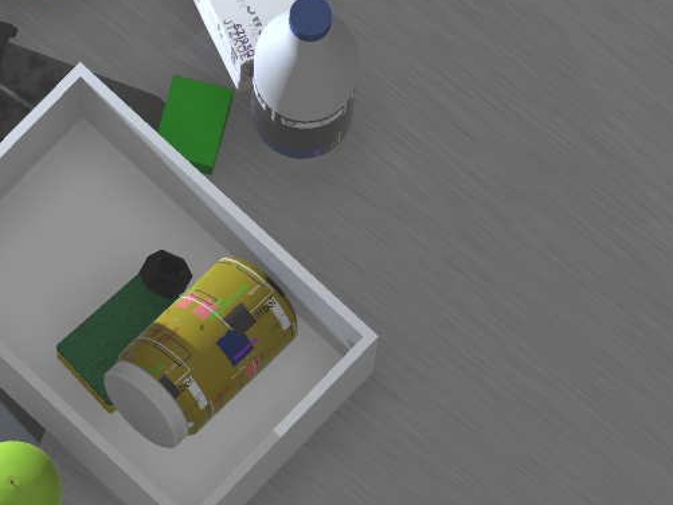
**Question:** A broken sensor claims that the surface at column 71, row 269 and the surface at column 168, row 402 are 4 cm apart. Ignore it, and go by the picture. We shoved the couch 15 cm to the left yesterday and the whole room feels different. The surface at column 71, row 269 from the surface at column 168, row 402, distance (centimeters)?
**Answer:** approx. 19 cm

